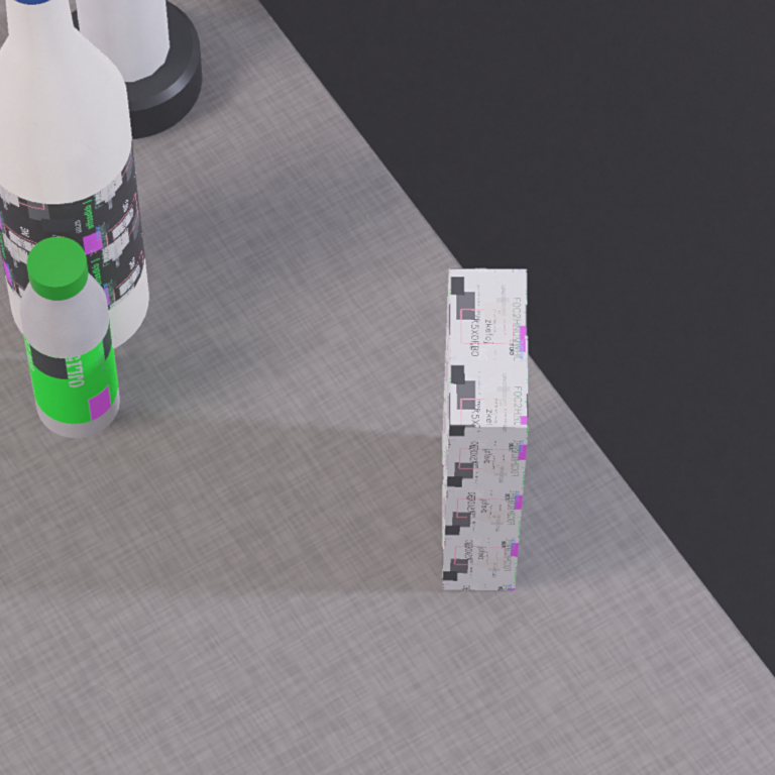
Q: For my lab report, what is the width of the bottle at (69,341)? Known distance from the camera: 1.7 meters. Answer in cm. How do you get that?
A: Depth ~ 170.0 cm (from the question)
Opposite edges: (25, 343), (110, 330)
Size in pixels = sqrt((110 - 25)**2 + (343 - 330)**2) = 86 px
Focal length ~ 3250 px
Real size = depth * size in pixels / focal length = 170.0 * 86 / 3250 = 4.5 cm
